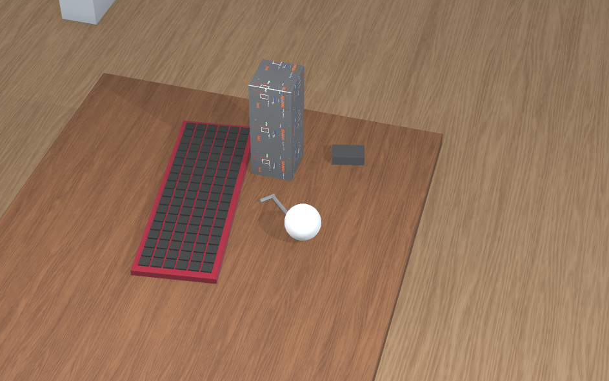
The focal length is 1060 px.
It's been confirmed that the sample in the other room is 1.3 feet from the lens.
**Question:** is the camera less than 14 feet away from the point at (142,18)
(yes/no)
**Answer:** yes

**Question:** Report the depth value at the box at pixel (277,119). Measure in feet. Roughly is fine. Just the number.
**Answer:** 5

